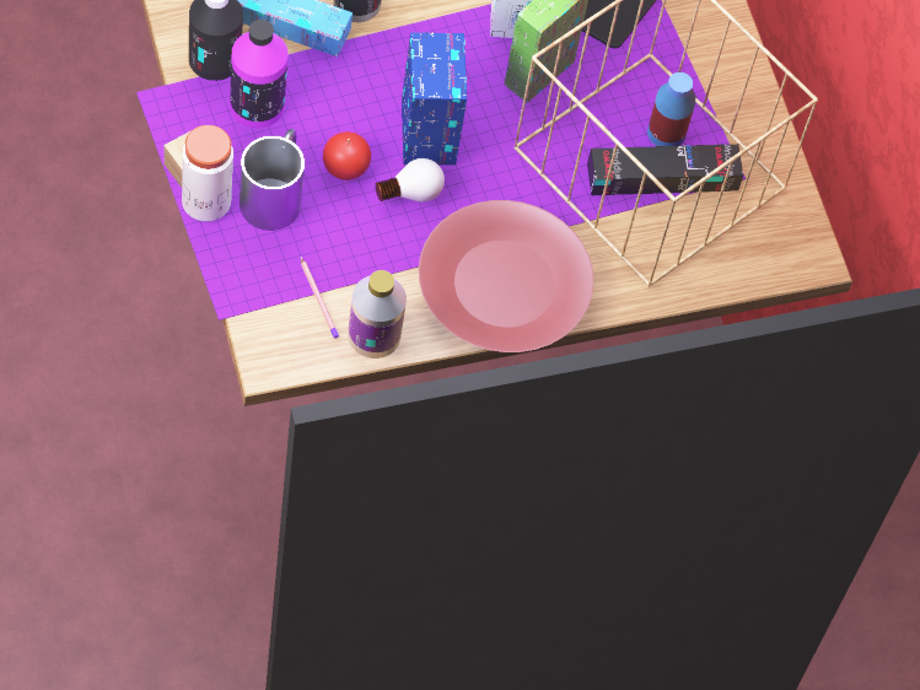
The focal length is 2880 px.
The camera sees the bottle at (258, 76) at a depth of 3.52 m.
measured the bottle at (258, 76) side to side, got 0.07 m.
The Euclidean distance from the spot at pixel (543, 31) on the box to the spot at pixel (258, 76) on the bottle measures 0.37 m.
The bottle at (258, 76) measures 0.07 m across.
